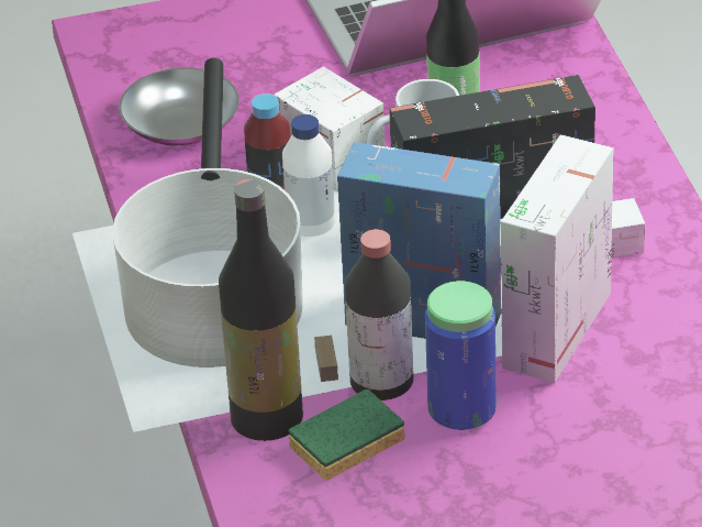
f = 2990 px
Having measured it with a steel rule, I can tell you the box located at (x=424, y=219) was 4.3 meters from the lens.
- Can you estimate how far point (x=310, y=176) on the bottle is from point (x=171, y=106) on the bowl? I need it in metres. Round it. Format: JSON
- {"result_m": 0.4}
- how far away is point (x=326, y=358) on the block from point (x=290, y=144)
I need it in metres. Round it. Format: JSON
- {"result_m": 0.4}
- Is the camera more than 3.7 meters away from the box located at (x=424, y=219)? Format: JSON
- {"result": true}
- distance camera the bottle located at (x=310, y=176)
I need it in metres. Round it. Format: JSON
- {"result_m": 4.6}
